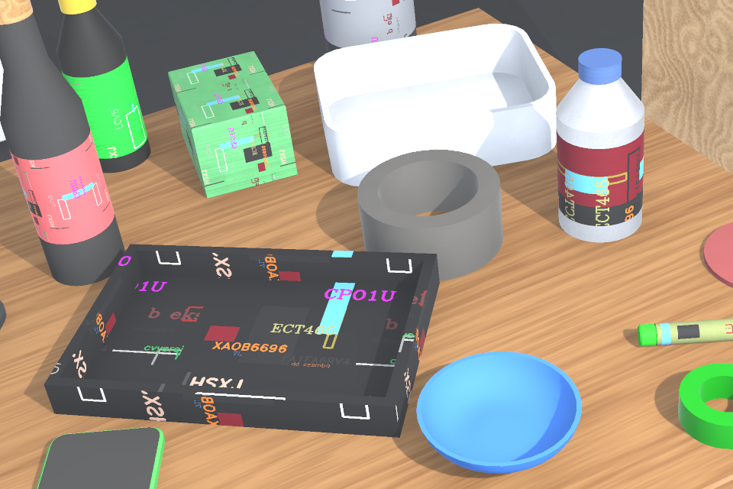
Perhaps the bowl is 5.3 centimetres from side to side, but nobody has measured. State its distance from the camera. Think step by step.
Real span ≈ 9.9 cm
Endpoints: (417, 412), (580, 412)
Span in the image = 580 − 417 = 163 px
Focal length ≈ 1190 px
Depth = focal length × real span ÷ span in the image = 1190 × 9.9 ÷ 163 = 72.3 cm
